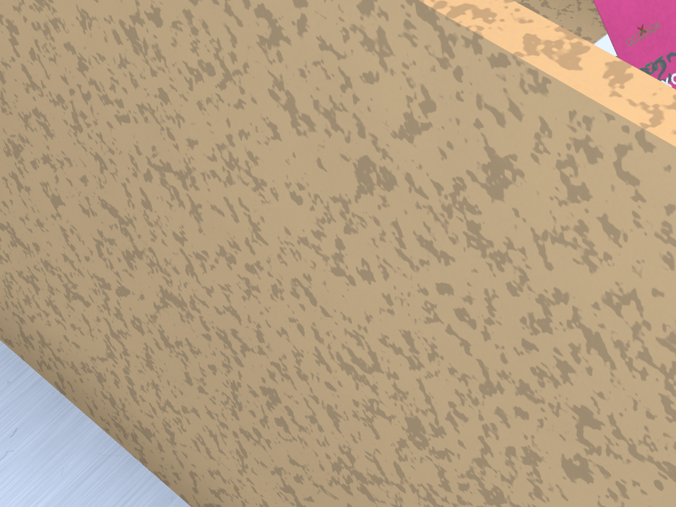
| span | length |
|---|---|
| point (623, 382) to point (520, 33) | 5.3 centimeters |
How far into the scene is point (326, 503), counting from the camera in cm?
34.4
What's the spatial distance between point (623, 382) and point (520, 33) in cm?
5.3
